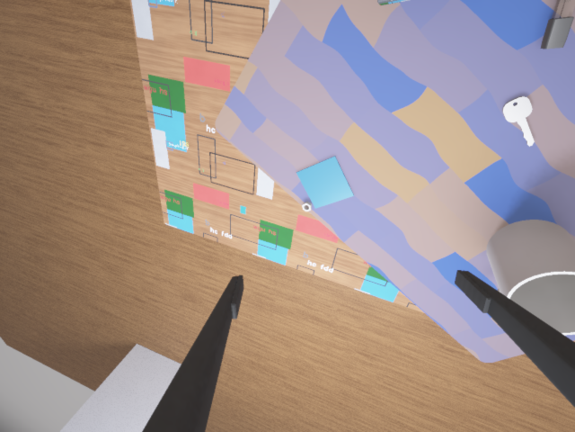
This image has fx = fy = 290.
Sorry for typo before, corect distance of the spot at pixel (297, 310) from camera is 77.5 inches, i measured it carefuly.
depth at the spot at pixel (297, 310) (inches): 77.5
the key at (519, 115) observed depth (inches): 13.8
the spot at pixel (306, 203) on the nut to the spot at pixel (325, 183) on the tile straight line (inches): 2.1
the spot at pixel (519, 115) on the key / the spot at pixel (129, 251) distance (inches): 99.1
